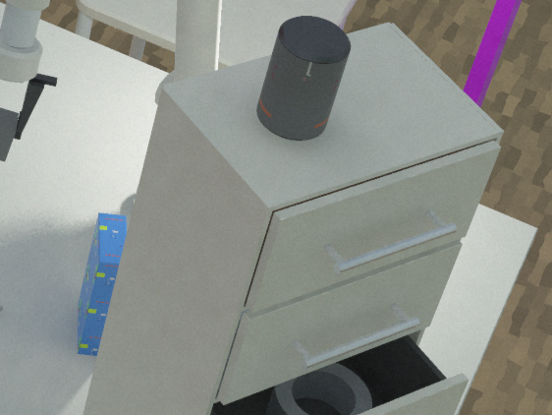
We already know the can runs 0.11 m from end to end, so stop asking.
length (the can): 0.11 m
